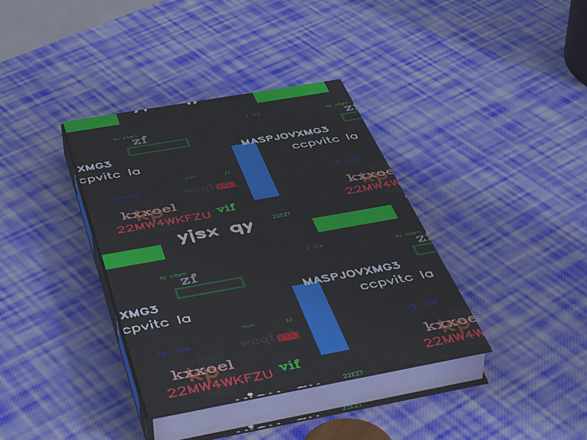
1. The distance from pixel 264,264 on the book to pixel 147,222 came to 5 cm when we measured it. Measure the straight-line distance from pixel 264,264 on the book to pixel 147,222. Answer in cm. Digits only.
5
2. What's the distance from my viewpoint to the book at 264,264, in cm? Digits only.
54.2
